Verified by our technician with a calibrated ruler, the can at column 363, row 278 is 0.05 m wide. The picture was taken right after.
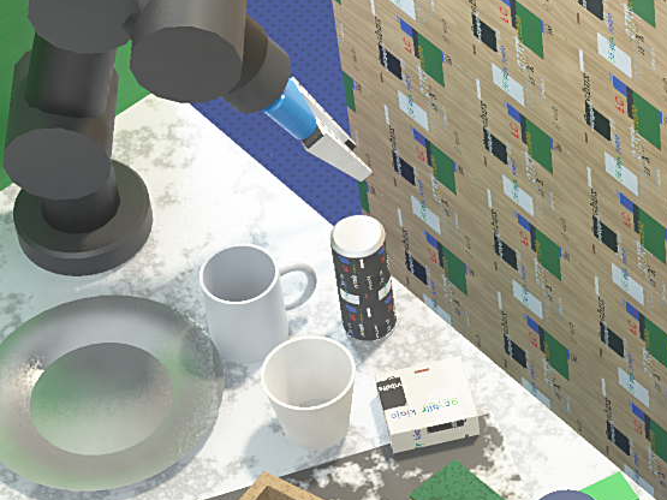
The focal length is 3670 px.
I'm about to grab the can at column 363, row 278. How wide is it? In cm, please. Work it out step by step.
Real size = 5.0 cm (given)
No estimate is needed, so the answer is 5.0 cm.
